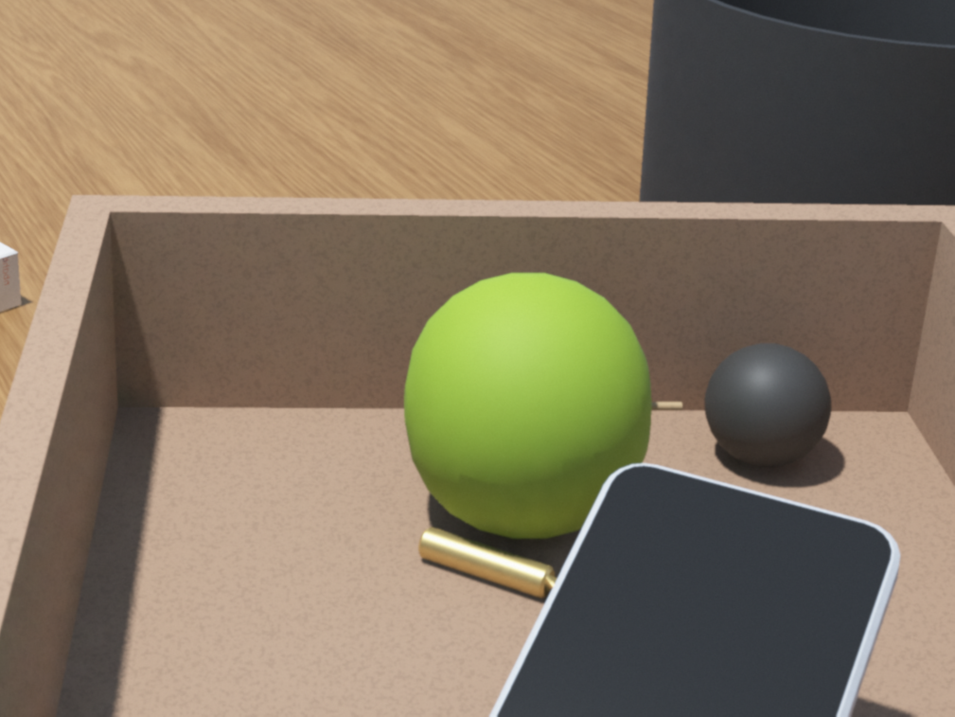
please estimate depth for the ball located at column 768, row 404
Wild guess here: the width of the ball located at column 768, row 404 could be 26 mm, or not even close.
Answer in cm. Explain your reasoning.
True size: about 3.9 cm
Opposite edges: (724, 361), (812, 449)
Size in the image = sqrt((812 - 724)^2 + (449 - 361)^2) = 124 px
Focal length: about 1740 px
Distance = focal length * true size / size in the image = 1740 * 3.9 / 124 = 54.7 cm
